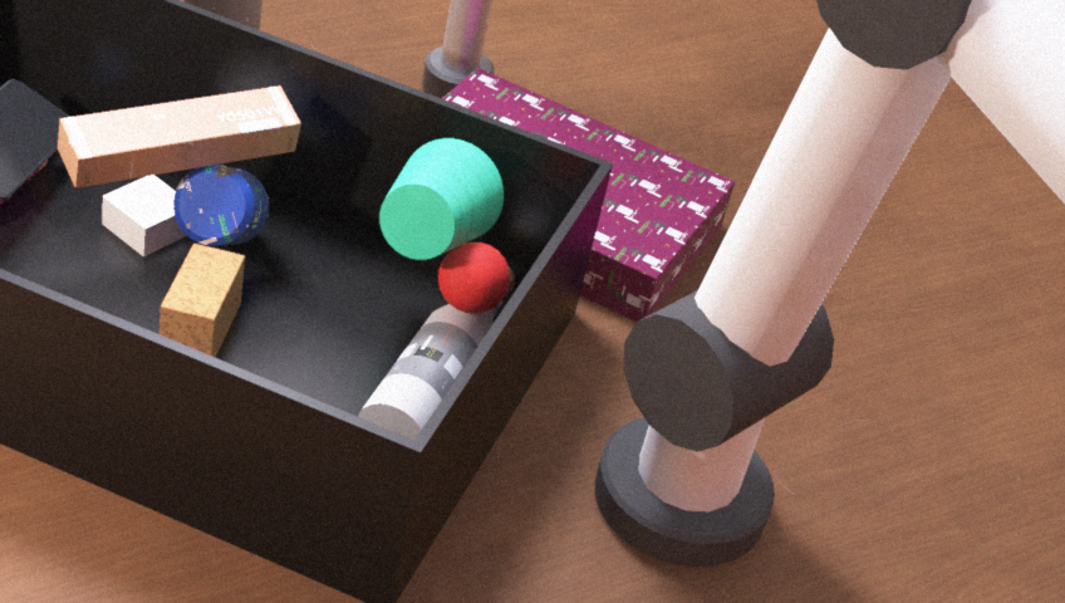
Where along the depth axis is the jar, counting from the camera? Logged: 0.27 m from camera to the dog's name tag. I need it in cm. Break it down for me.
Physical size ≈ 8.5 cm
Edge pixels: (173, 204), (268, 204)
Apparent size = 268 - 173 = 95 px
Focal length ≈ 1800 px
Depth = focal length * physical size / apparent size = 1800 * 8.5 / 95 = 161.1 cm
